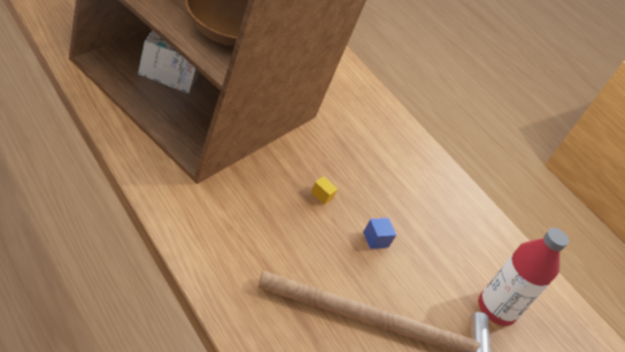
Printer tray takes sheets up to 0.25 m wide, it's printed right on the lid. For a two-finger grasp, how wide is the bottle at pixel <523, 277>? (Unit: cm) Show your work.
Distance from the camera ≈ 105.5 cm
Edge pixels: (508, 260), (542, 290)
Size in the image = √((542 - 508)² + (290 - 260)²) = 45 px
Focal length ≈ 750 px
Actual size = distance from the camera × size in the image / focal length = 105.5 × 45 / 750 = 6.3 cm
